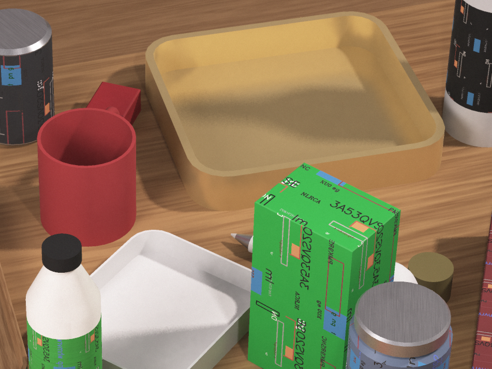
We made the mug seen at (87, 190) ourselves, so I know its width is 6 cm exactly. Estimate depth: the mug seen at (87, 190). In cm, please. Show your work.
Actual size ~ 6.0 cm (given)
Opposite edges: (39, 179), (135, 175)
Size in the image = sqrt((135 - 39)**2 + (179 - 175)**2) = 96 px
Focal length ~ 1980 px
Depth = focal length * actual size / size in the image = 1980 * 6.0 / 96 = 123.8 cm
